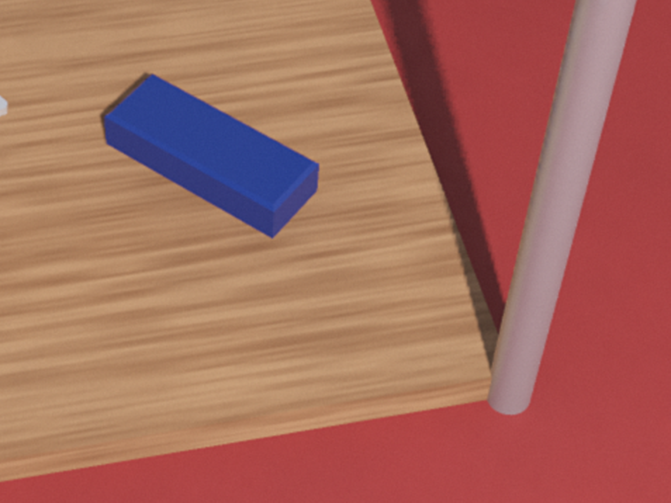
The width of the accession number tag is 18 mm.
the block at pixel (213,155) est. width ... 25 mm
